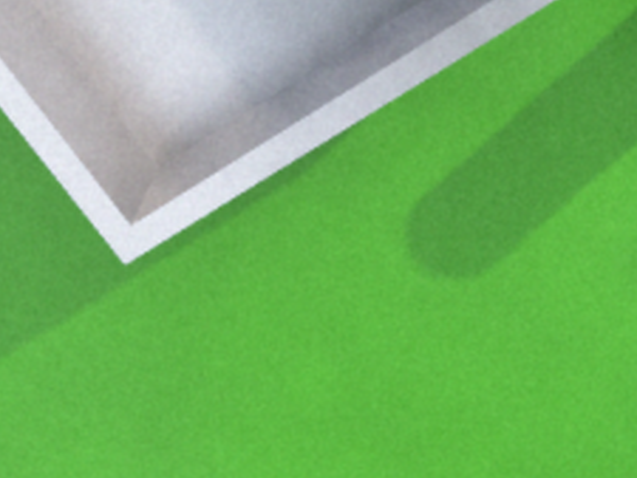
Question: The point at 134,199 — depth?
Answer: 0.214m.

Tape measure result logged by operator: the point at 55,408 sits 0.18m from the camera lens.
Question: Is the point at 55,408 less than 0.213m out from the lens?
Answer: Yes.

